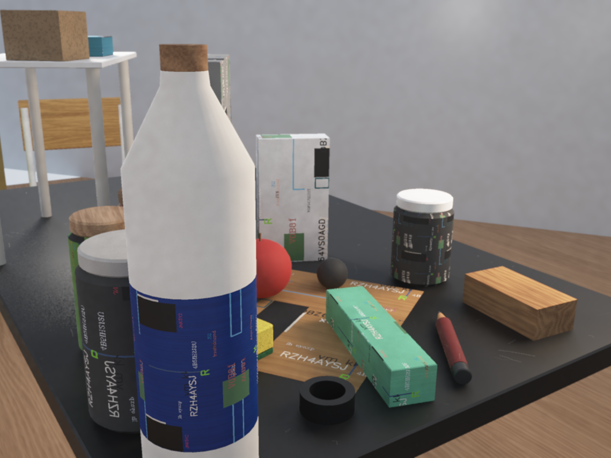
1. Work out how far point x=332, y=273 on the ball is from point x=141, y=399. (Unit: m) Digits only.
0.39
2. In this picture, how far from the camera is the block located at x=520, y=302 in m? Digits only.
0.715
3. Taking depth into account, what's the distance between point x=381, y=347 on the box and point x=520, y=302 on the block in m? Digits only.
0.201
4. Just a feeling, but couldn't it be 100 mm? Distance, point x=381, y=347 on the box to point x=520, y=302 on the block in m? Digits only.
0.201
